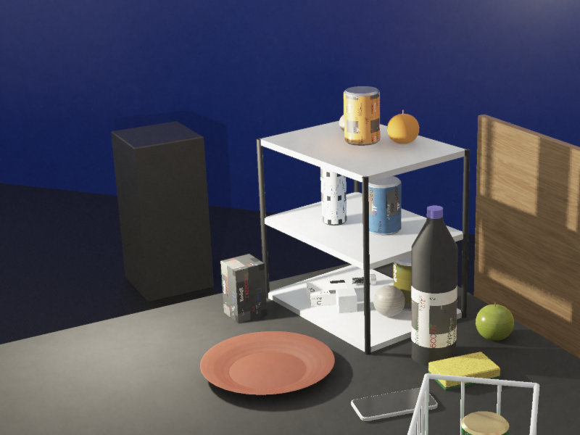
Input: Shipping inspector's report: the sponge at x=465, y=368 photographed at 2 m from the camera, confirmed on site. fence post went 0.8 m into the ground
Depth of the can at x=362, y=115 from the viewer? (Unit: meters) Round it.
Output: The range from the camera to the can at x=362, y=115 is 2.2 m.
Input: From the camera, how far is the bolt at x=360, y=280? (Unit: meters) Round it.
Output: The bolt at x=360, y=280 has a depth from the camera of 2.4 m.
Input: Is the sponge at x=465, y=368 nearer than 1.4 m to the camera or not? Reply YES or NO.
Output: NO
